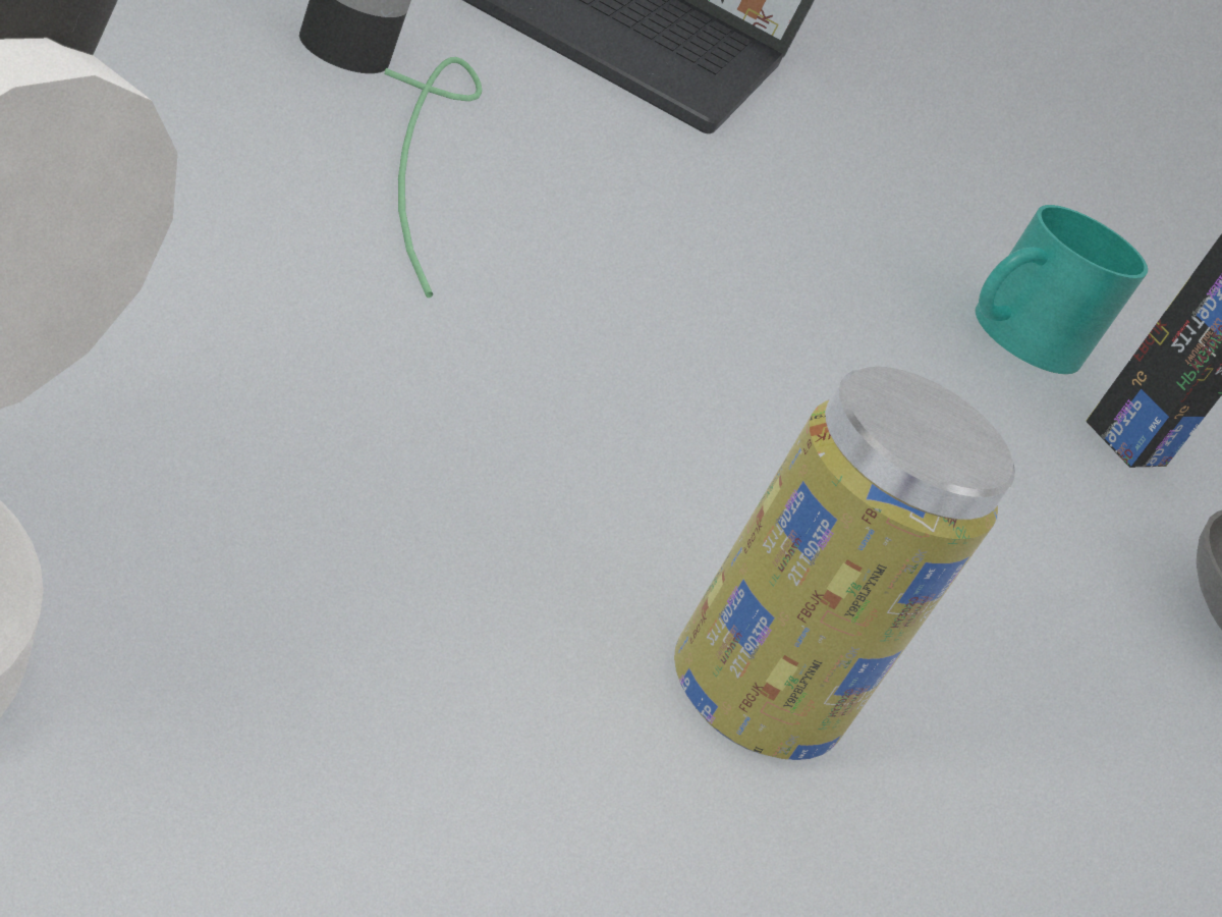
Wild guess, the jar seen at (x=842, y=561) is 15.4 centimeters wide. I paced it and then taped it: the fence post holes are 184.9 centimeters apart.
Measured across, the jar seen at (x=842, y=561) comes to 7.8 centimeters.
